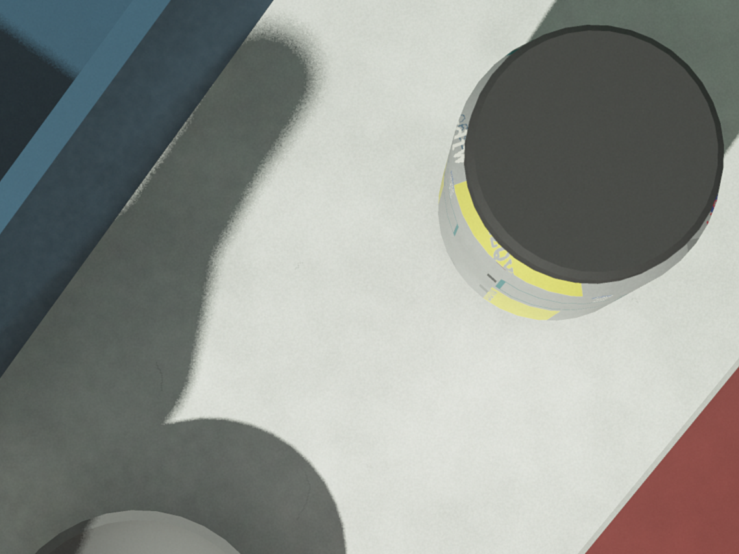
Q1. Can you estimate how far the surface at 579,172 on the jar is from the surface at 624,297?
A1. 13.2 cm

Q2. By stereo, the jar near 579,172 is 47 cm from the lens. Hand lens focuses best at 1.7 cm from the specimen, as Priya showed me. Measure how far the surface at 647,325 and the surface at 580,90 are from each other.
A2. 14.4 cm

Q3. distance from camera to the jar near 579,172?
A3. 47 cm

